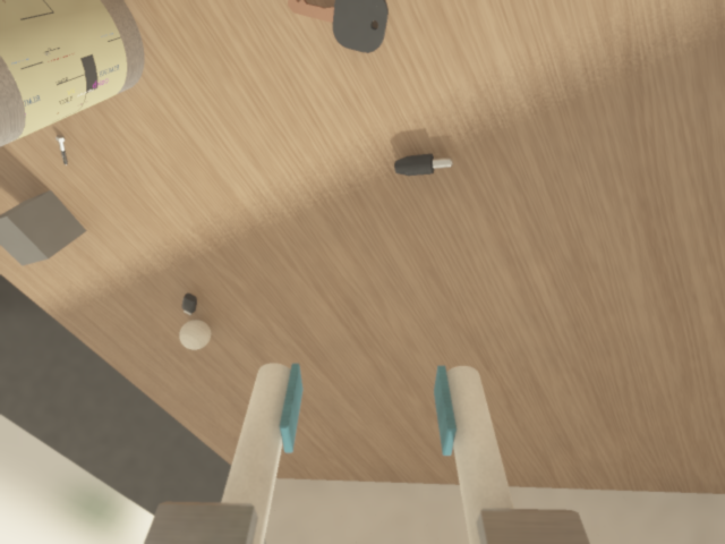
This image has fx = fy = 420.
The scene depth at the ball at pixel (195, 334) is 38.6 cm.
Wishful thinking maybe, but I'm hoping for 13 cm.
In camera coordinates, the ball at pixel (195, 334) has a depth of 38.6 cm.
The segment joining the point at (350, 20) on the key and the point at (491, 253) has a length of 15.1 cm.
